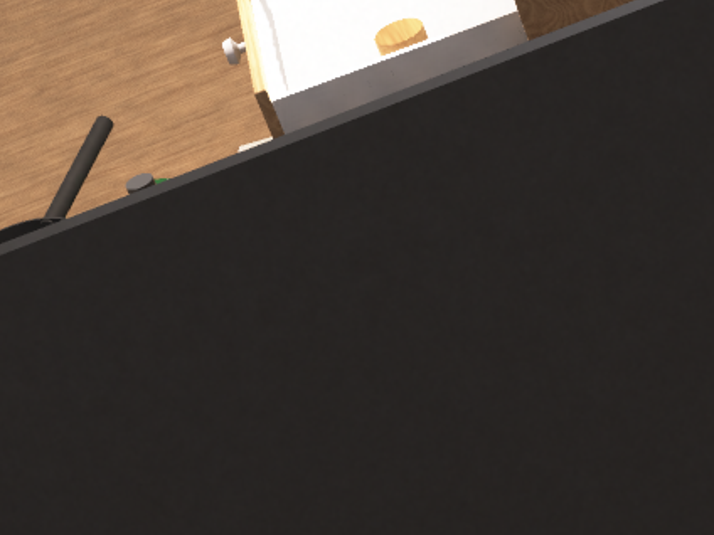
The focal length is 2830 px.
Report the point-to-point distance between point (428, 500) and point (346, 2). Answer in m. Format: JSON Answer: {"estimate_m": 0.6}
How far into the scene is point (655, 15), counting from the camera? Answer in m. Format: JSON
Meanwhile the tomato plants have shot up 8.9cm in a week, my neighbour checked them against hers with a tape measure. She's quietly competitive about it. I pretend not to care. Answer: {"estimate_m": 2.4}
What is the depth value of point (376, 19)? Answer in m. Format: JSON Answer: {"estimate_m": 2.88}
